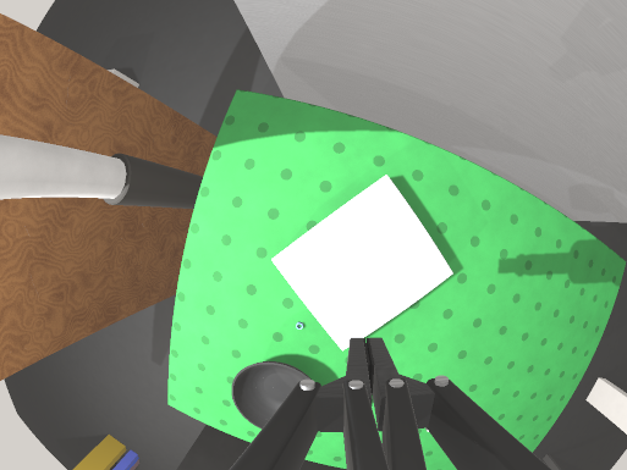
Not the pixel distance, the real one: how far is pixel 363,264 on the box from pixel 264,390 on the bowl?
~25.9 centimetres.
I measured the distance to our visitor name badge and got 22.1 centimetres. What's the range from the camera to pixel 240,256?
~36.7 centimetres.
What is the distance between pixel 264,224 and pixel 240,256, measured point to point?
~5.9 centimetres.
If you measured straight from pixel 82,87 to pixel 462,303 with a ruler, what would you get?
~74.3 centimetres.
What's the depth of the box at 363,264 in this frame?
~31.2 centimetres.
